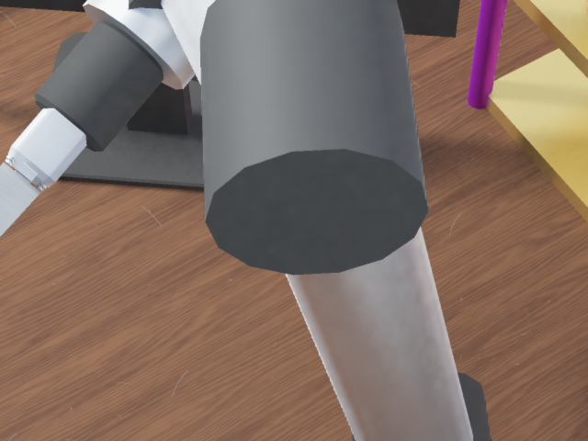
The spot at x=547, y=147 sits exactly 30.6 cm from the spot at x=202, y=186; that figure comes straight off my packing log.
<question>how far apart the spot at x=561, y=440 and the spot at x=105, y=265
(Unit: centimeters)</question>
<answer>40.6</answer>
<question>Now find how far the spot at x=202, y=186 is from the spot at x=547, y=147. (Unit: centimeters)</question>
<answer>30.6</answer>
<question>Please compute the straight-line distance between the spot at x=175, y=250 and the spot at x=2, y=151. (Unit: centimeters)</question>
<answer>19.5</answer>
